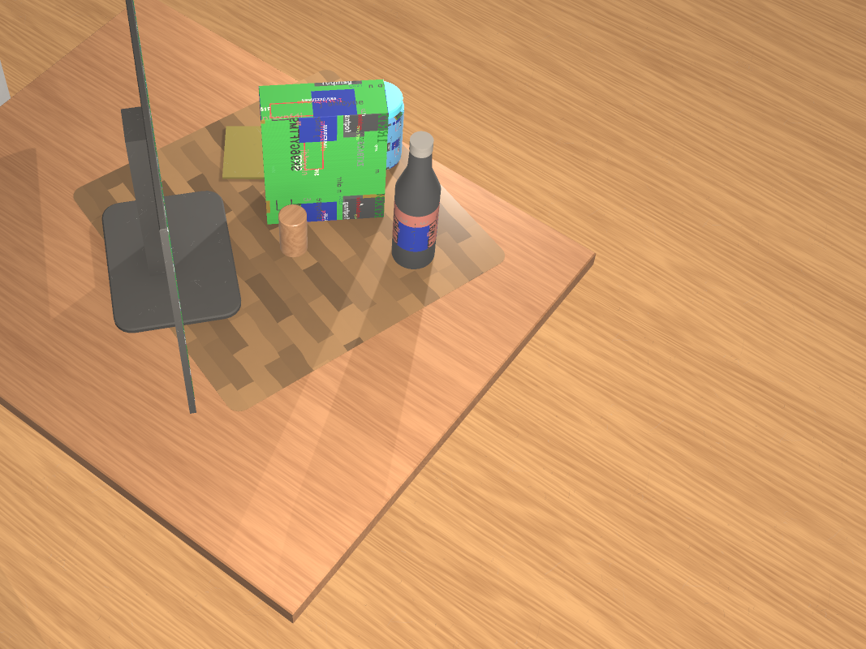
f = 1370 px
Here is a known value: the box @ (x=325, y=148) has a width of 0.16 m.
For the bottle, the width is 0.06 m.
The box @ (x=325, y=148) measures 0.16 m across.
